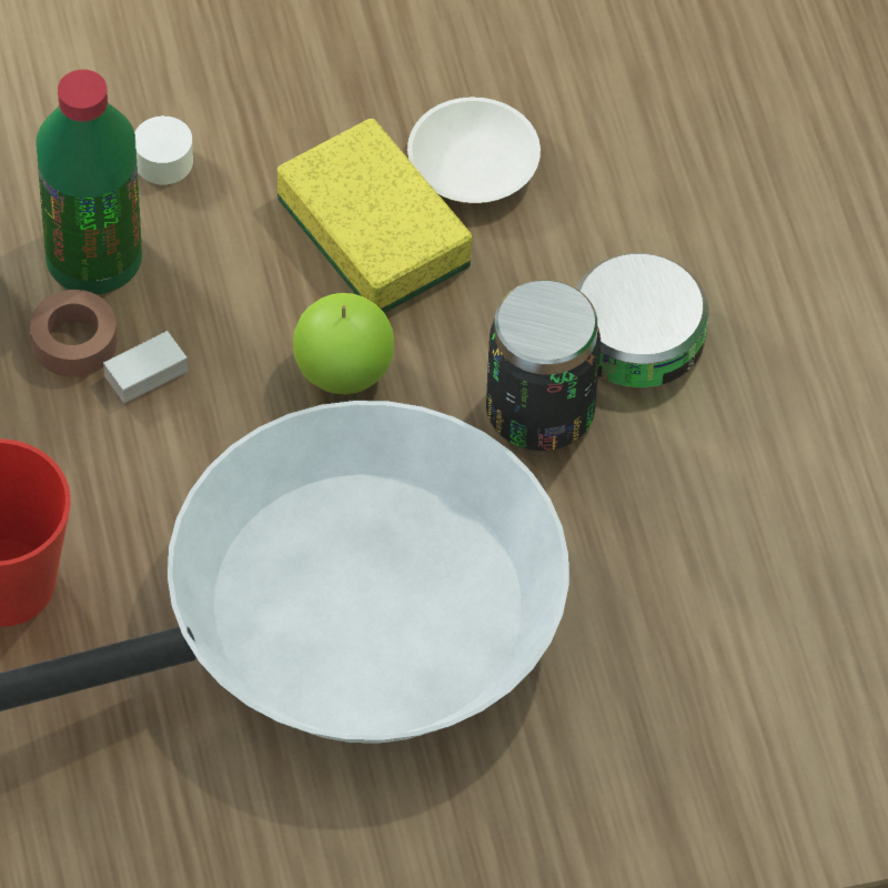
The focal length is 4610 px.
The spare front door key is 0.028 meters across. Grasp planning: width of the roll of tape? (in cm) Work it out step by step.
Depth ≈ 288.1 cm
Edges: (31, 333), (115, 333)
Size in pixels = 115 - 31 = 84 px
Actual size = depth × size in pixels / focal length = 288.1 × 84 / 4610 = 5.2 cm
